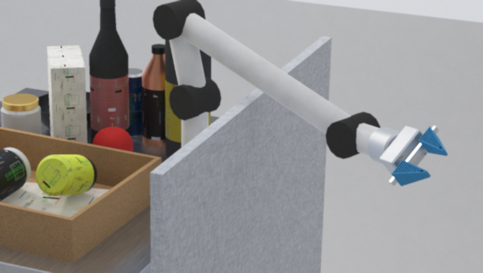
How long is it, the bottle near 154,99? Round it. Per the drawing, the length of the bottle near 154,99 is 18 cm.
18 cm
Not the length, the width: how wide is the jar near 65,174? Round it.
approx. 6 cm
